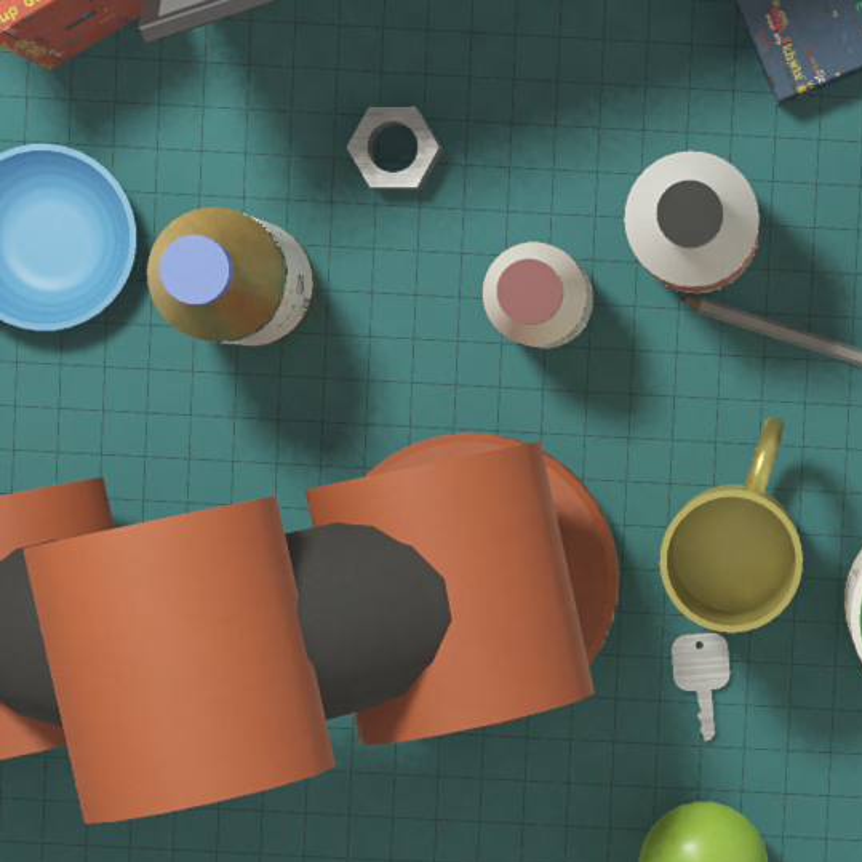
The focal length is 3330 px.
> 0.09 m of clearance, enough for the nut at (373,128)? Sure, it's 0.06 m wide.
Yes.
